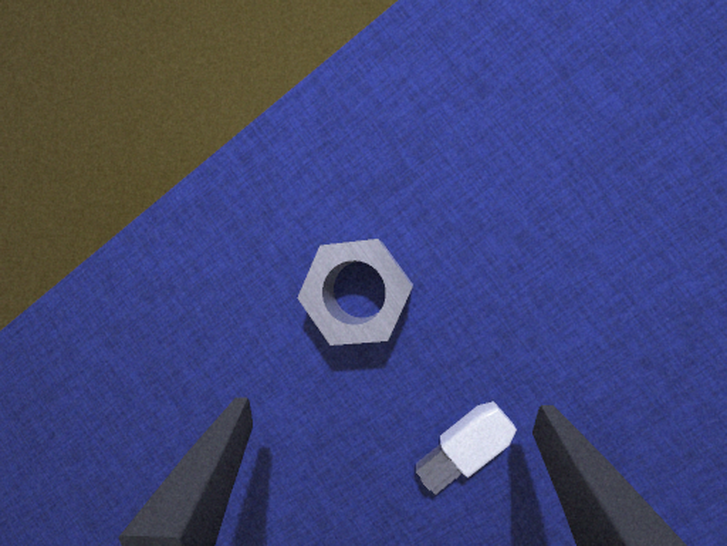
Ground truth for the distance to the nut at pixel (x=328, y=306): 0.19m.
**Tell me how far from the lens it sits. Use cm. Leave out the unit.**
19

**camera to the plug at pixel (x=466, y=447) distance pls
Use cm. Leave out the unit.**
18.7

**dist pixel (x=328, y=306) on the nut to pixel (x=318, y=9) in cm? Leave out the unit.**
111.5

